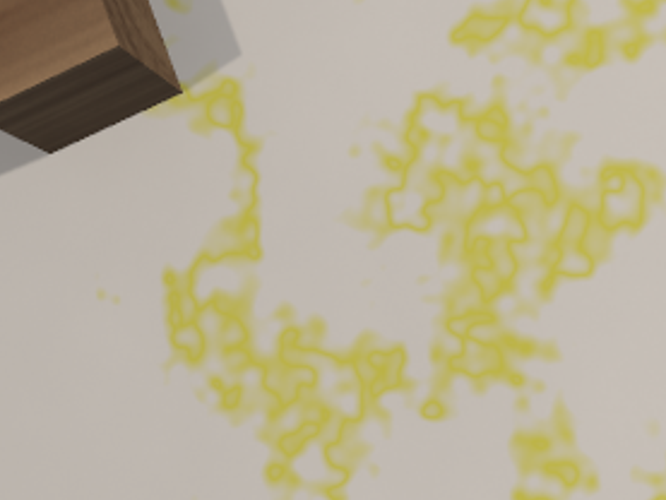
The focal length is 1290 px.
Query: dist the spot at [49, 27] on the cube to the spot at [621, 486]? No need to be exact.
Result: approximately 13 cm
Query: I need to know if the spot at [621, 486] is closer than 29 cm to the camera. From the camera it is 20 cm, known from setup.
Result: yes
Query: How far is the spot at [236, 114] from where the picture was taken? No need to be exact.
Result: approximately 23 cm
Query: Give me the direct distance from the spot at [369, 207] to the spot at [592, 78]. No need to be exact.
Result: approximately 4 cm
